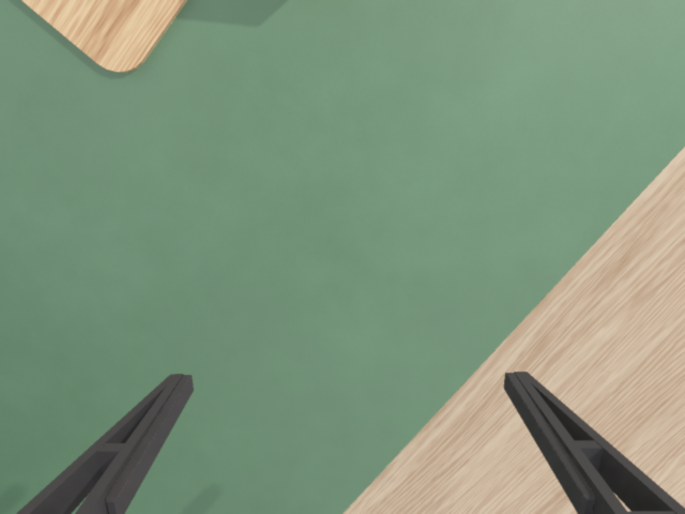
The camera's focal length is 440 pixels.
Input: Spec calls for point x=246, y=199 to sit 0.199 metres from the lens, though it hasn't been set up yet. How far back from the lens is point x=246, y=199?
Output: around 0.184 metres
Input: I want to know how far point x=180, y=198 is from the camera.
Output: around 0.183 metres
